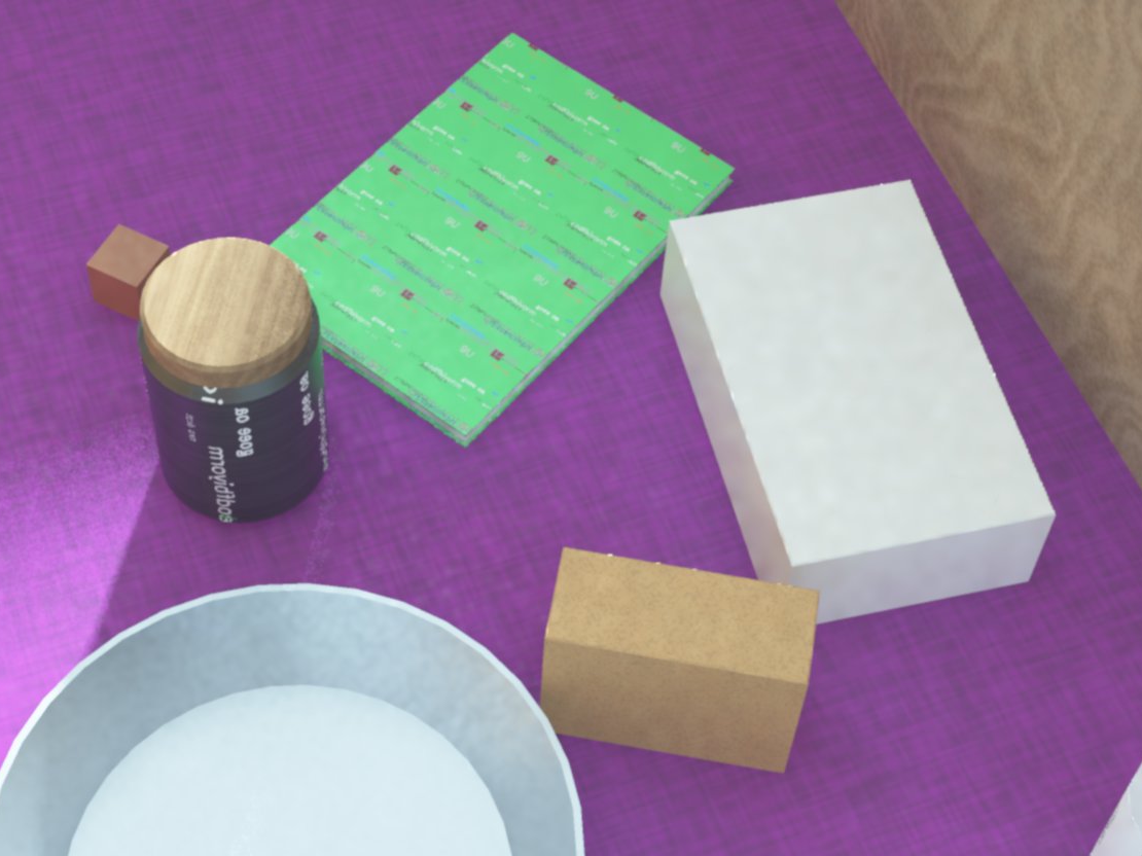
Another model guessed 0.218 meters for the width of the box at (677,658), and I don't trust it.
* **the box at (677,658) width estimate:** 0.107 meters.
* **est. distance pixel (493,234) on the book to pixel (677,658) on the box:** 0.296 meters.
